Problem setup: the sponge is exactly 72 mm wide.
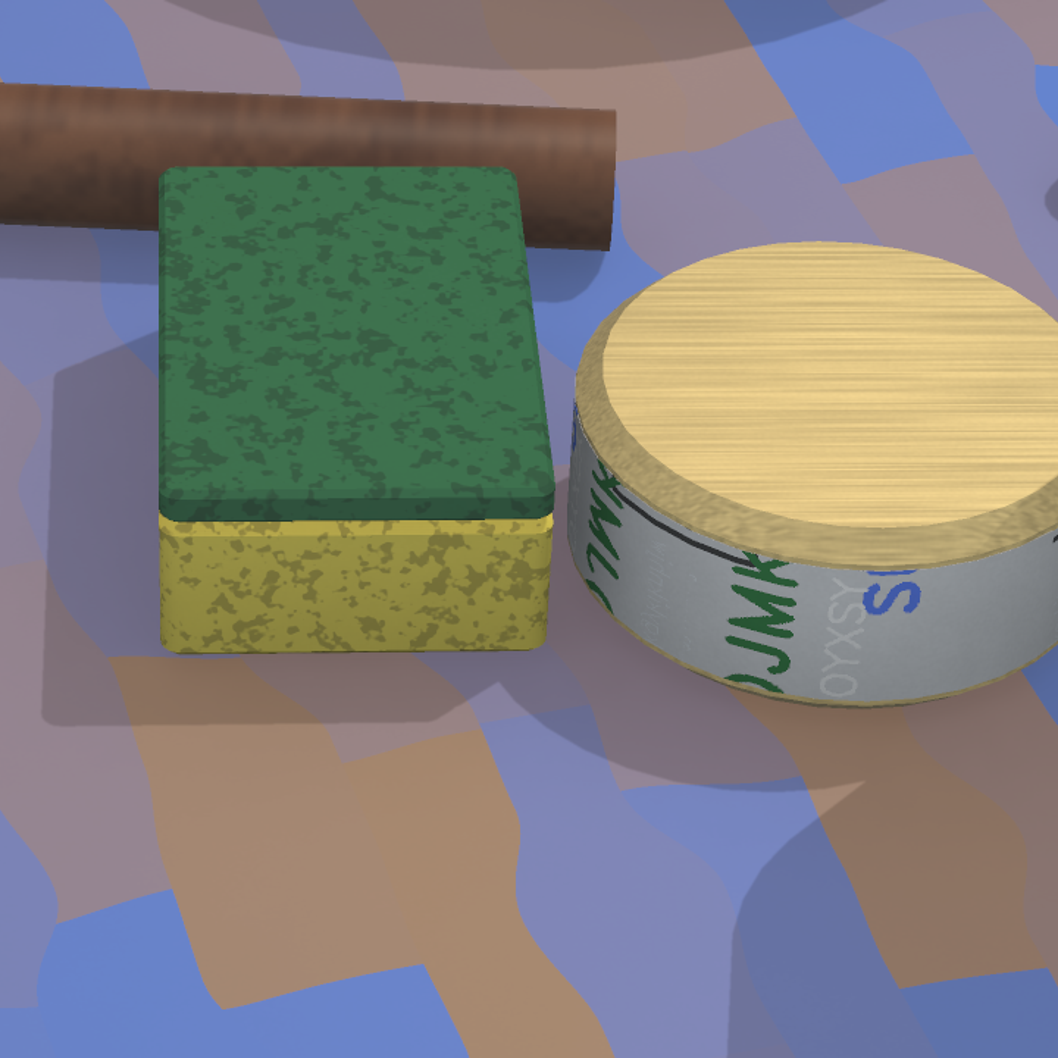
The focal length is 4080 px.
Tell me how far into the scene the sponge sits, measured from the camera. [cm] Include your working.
Physical span = 7.2 cm (your figure)
Edges: (159, 409), (544, 409)
Apparent span = 544 - 159 = 385 px
Depth = focal length * physical span / apparent span = 4080 * 7.2 / 385 = 76.3 cm
